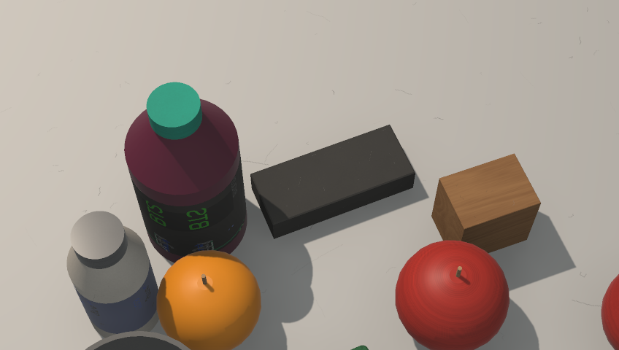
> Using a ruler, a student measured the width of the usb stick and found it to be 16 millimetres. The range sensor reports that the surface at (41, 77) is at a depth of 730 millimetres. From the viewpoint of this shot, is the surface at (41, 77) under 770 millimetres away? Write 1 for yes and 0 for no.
1
